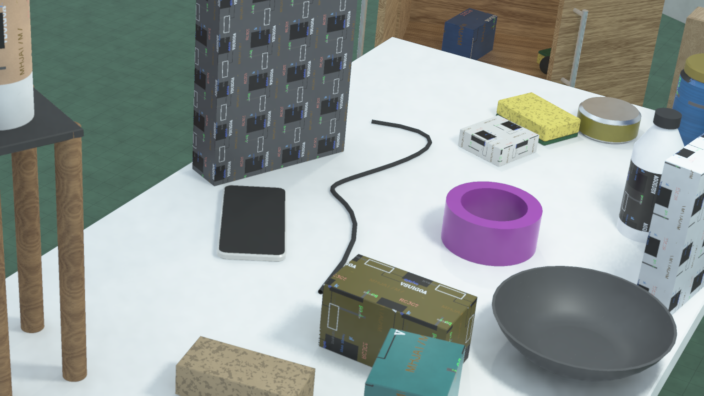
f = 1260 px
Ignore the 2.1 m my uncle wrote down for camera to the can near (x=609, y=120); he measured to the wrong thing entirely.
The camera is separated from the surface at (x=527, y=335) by 1.268 m.
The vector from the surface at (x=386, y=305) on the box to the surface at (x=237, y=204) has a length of 0.333 m.
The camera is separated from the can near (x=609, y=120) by 1.673 m.
